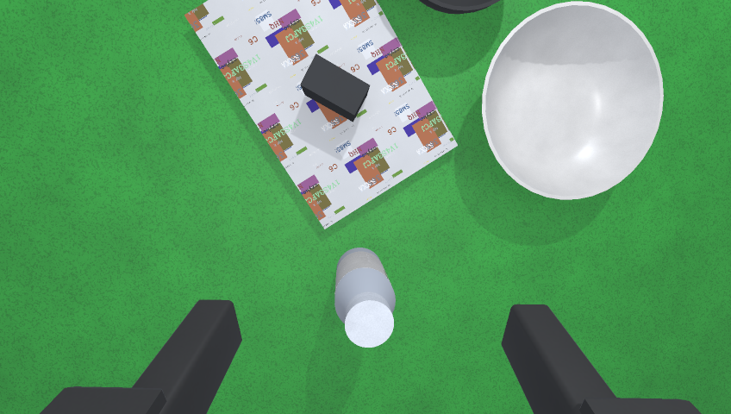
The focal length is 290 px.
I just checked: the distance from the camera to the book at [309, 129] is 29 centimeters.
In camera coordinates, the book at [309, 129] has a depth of 29 centimeters.
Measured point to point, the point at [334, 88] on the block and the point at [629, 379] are 49 centimeters apart.
